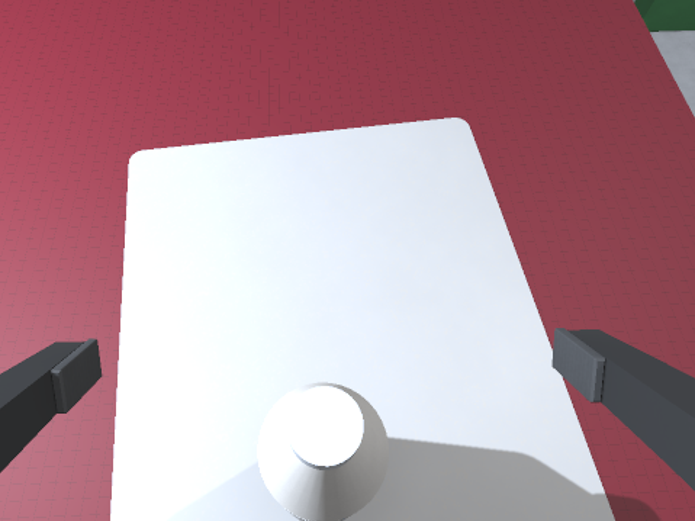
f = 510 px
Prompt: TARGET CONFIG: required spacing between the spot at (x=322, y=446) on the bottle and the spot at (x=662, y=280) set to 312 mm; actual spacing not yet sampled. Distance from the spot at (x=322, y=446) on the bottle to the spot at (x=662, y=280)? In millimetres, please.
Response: 388 mm

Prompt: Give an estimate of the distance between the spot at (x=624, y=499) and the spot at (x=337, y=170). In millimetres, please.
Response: 350 mm

